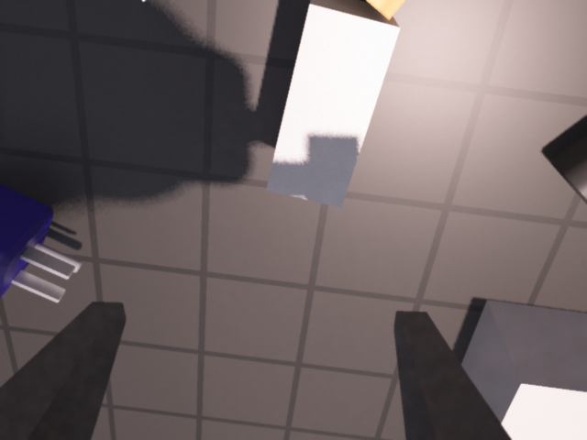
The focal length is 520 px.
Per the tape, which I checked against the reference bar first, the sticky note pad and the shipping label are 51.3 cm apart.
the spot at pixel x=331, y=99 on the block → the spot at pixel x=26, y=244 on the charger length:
12 cm.
